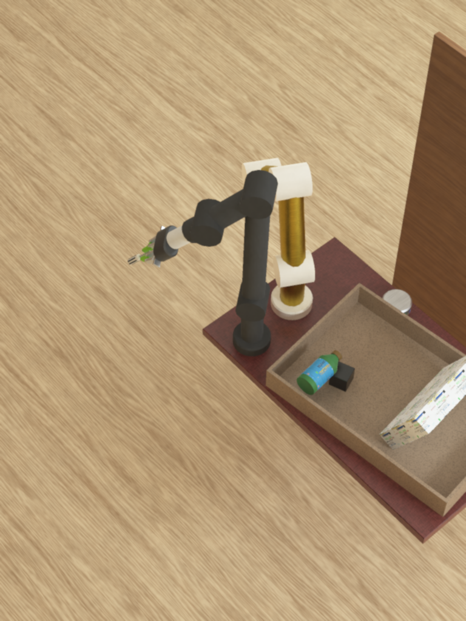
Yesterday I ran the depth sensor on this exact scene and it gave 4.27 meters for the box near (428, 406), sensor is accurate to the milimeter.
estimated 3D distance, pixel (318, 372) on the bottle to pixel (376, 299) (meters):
0.42
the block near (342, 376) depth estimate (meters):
4.57
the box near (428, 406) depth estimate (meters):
4.27
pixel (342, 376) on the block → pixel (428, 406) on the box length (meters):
0.4
